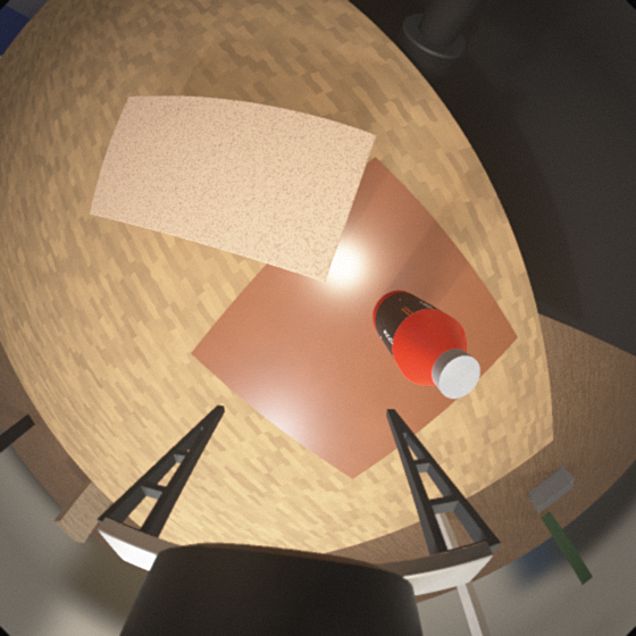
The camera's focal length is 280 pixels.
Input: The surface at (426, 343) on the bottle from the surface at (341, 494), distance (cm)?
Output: 33.9 cm
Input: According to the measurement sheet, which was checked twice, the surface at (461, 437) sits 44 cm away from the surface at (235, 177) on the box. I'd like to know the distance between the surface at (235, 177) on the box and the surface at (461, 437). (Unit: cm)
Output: 44 cm
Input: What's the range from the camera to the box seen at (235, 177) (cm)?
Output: 19.4 cm
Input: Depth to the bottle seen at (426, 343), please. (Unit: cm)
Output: 17.9 cm
